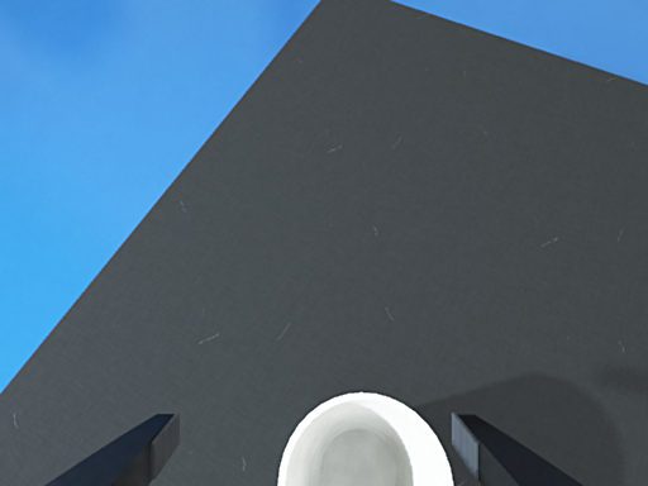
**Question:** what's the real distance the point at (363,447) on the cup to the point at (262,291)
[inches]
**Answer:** ~5.8 in

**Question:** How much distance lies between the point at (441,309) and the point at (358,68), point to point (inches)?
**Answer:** ~11.1 in

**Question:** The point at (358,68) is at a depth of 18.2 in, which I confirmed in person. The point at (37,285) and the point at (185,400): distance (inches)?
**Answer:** ~36.6 in

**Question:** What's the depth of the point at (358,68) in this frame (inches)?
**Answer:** 18.2 in

